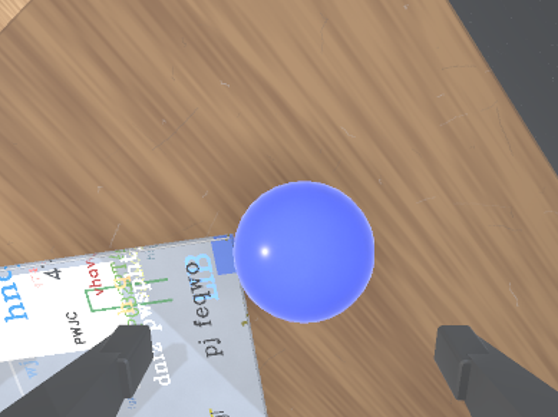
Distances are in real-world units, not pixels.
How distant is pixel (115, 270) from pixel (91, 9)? About 129 millimeters
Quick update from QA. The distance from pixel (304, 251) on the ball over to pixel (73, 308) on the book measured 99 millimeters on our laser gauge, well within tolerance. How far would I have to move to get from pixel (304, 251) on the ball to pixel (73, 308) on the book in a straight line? 99 millimeters
